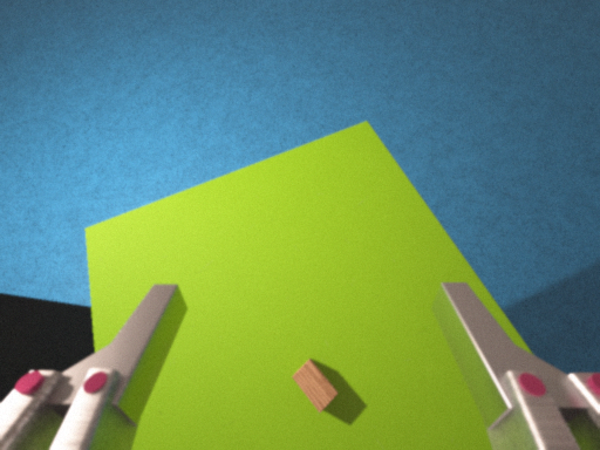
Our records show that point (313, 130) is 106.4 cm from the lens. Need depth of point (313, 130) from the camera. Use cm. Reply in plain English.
It's 106.4 cm.
